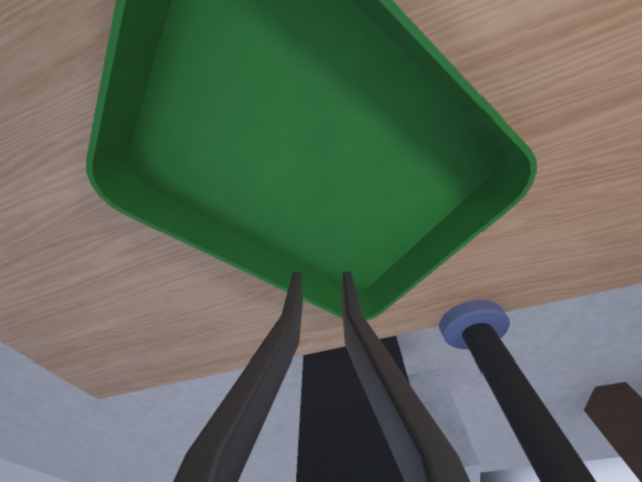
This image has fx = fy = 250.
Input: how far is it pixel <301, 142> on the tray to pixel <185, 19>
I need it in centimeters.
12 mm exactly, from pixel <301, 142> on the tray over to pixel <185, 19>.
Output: About 11.9 cm, going by the photo. Is 12 mm a typo?
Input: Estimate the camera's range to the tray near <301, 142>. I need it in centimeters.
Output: 23.3 cm
